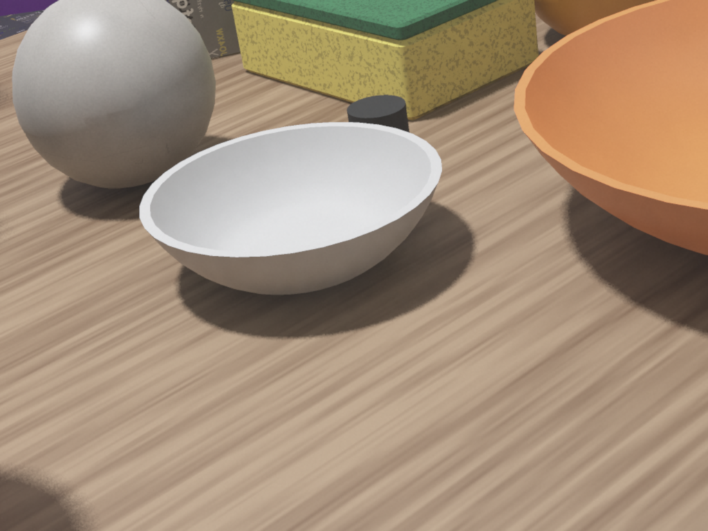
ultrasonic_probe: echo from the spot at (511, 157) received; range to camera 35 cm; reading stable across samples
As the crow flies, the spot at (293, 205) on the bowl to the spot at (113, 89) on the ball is 5 cm.
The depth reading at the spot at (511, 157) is 35 cm.
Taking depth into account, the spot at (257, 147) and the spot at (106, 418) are 9 cm apart.
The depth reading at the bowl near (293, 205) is 33 cm.
